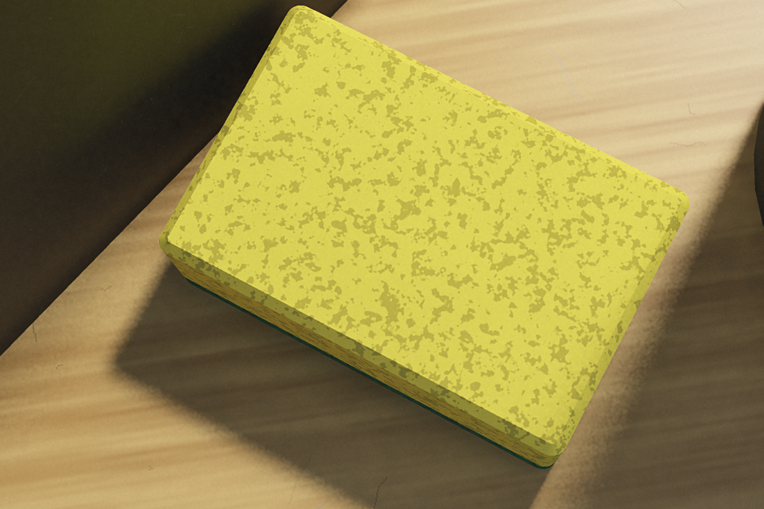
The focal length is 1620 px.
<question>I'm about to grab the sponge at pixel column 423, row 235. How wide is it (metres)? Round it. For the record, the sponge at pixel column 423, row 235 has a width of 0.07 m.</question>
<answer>0.07 m</answer>
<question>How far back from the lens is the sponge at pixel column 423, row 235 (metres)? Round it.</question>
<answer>0.35 m</answer>
